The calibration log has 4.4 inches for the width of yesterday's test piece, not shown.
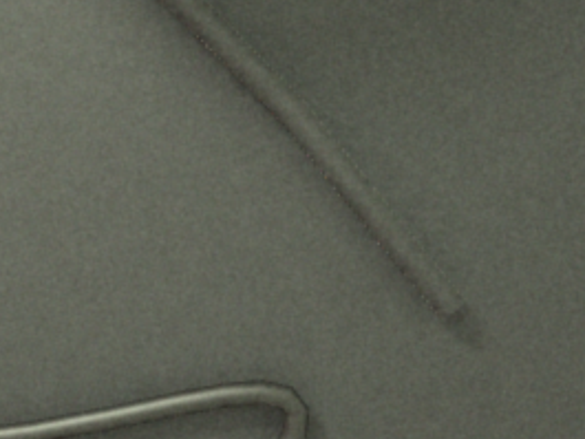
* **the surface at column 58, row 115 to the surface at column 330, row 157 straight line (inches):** 2.4
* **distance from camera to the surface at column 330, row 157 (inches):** 6.4
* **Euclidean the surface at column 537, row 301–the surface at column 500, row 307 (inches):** 0.3
